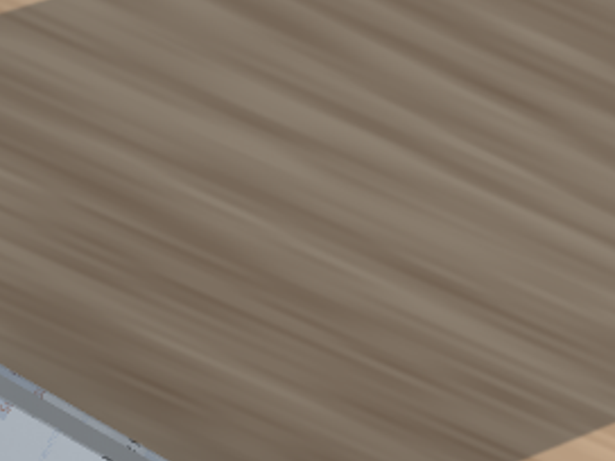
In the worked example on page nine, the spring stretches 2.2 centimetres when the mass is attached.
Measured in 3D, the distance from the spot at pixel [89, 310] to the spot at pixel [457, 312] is 7.6 centimetres.
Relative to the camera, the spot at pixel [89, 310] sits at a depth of 16.8 centimetres.
